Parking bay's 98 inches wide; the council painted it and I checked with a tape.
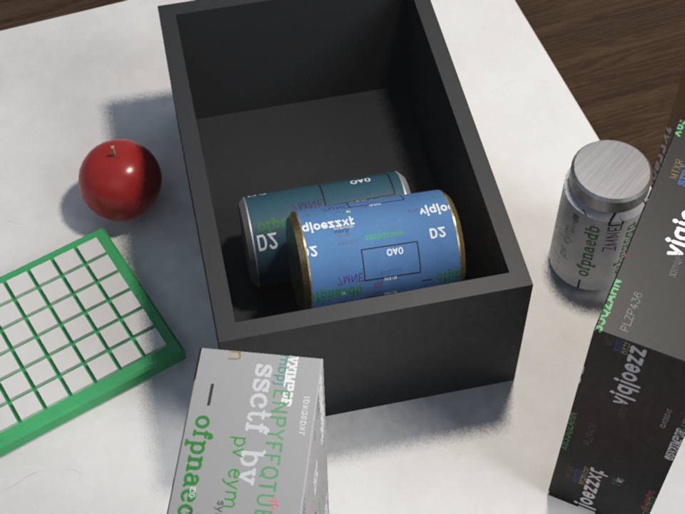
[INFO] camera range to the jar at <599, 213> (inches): 34.5
